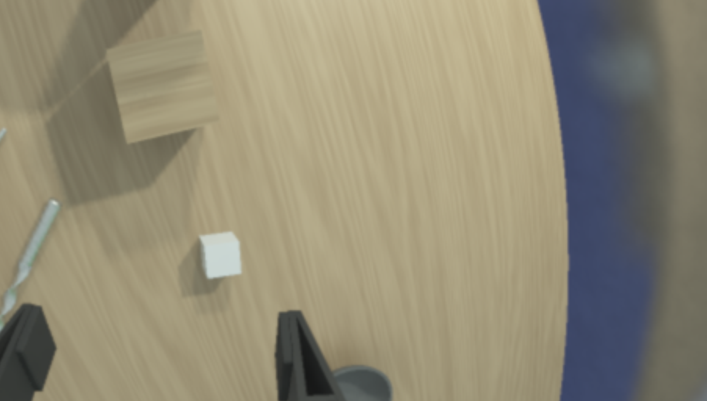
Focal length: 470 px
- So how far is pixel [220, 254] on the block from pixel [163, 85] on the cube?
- around 12.4cm
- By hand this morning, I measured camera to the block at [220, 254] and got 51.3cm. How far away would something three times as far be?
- 153.9cm
